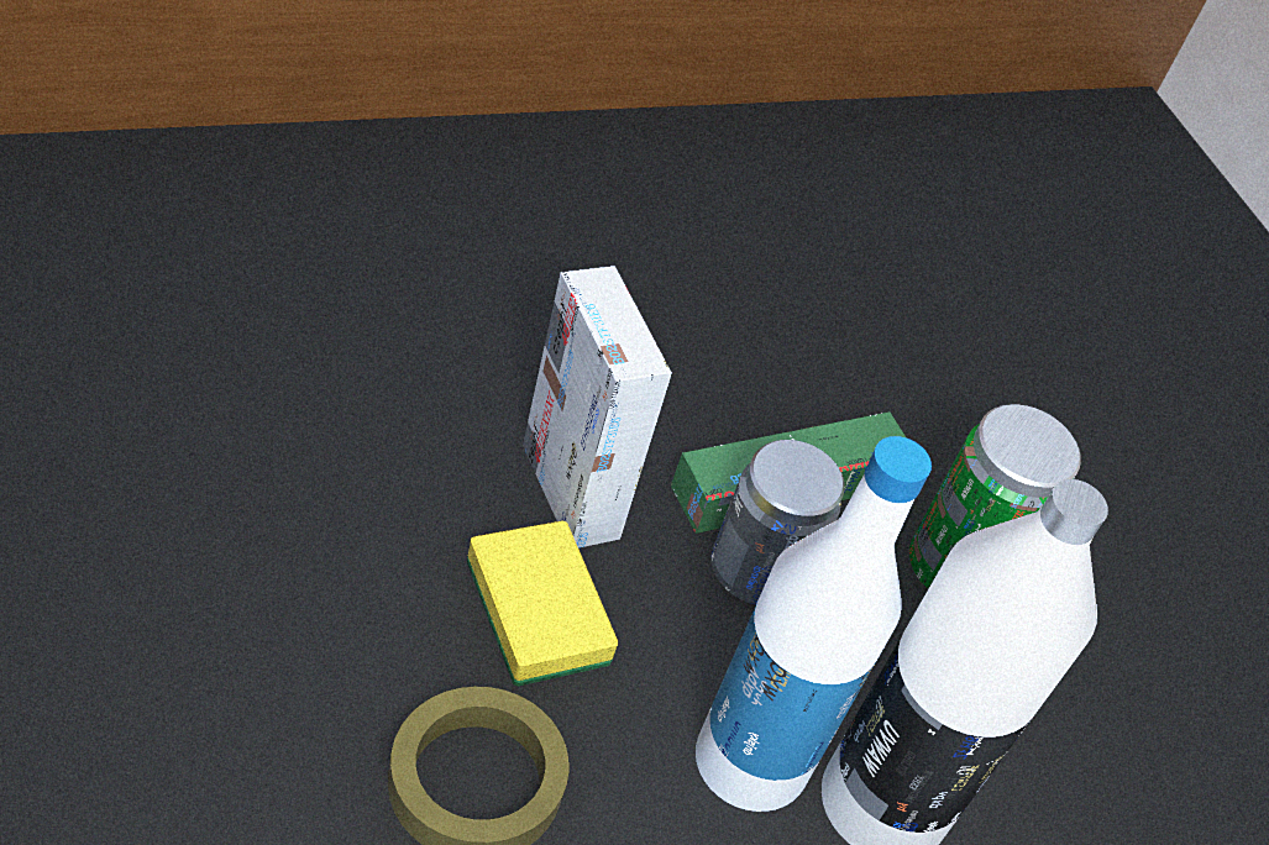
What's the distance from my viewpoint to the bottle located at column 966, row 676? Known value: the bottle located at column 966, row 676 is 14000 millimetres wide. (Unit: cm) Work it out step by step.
14000 millimetres can't be right, so I'll go by the picture.
Actual span ≈ 8.3 cm
Edge pixels: (911, 621), (1034, 712)
Span in the image = √((1034 - 911)² + (712 - 621)²) = 153 px
Focal length ≈ 1550 px
Distance = focal length × actual span / span in the image = 1550 × 8.3 / 153 = 84.1 cm
